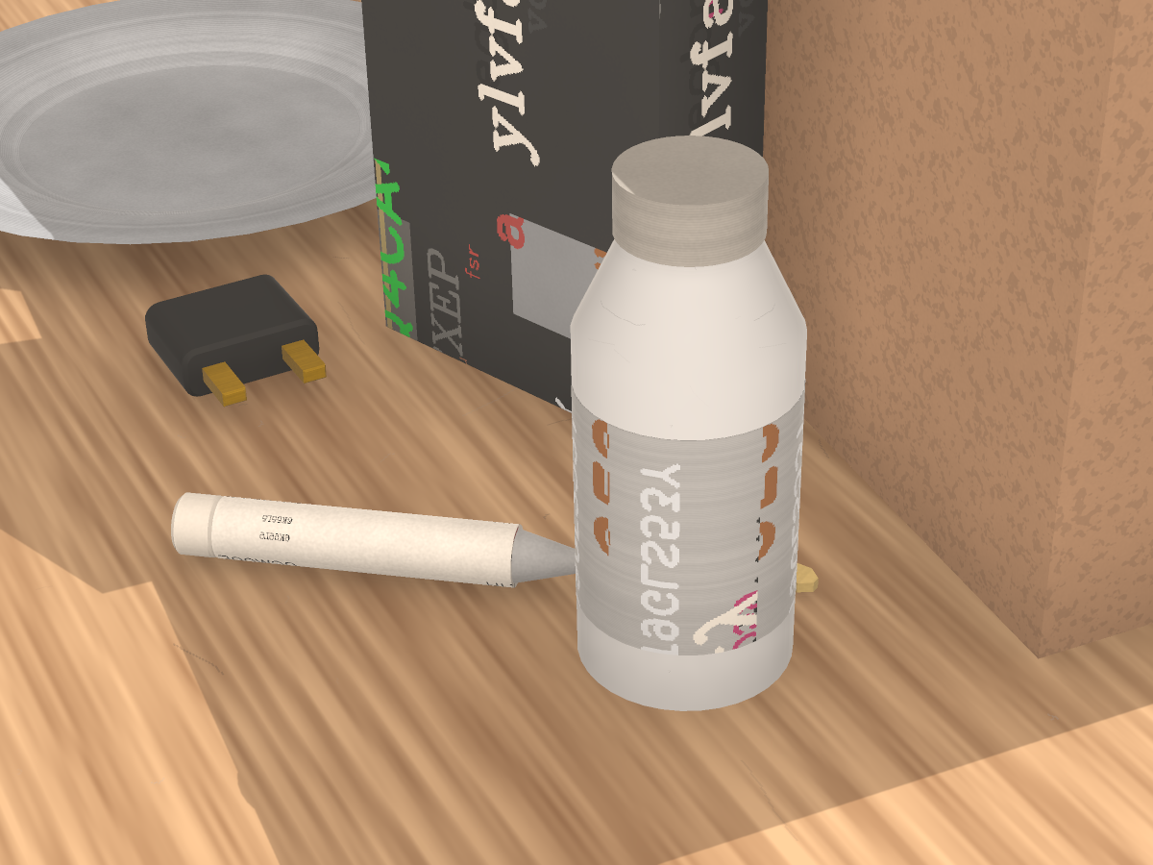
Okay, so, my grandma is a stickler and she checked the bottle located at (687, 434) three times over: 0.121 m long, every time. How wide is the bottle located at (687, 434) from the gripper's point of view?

0.046 m wide.

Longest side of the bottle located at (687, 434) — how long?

No need to estimate: it's 0.121 m.

